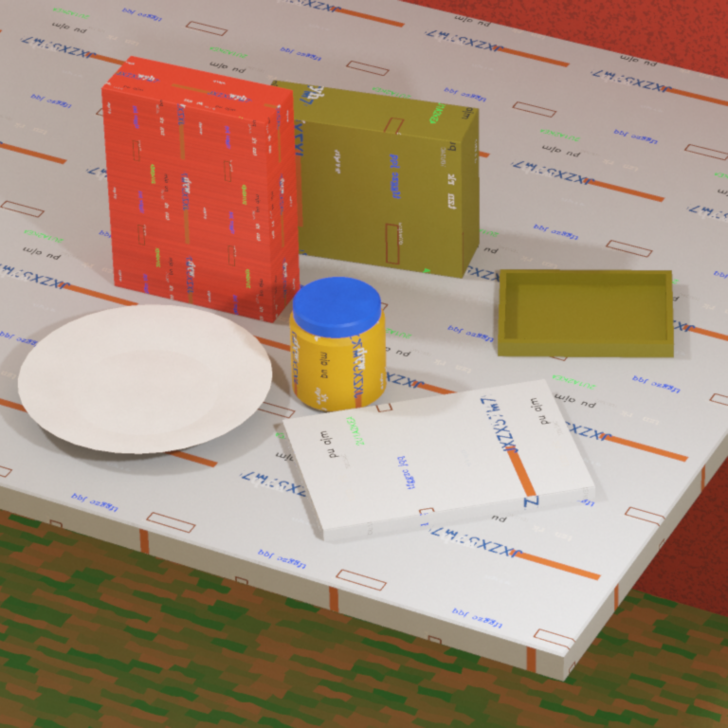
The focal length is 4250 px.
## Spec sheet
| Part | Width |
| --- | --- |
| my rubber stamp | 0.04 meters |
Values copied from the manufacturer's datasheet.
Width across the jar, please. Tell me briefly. Measured across, the jar comes to 0.08 meters.
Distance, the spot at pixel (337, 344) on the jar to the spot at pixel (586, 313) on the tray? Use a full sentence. From the spot at pixel (337, 344) on the jar to the spot at pixel (586, 313) on the tray it is 0.28 meters.
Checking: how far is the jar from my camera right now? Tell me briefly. The jar is at a depth of 3.74 meters.
